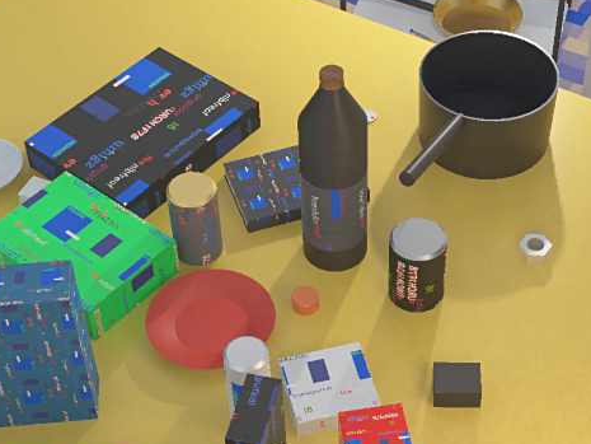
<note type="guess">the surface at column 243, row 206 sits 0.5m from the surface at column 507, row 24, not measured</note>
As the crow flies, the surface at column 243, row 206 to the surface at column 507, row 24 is 1.94m.
